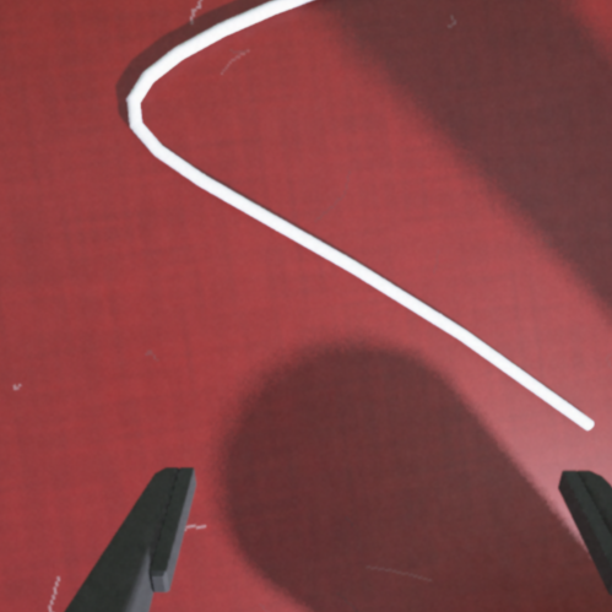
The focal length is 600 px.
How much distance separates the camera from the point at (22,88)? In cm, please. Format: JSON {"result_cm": 17.5}
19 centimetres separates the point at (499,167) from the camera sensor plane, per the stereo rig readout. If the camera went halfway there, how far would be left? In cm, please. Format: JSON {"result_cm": 9.5}
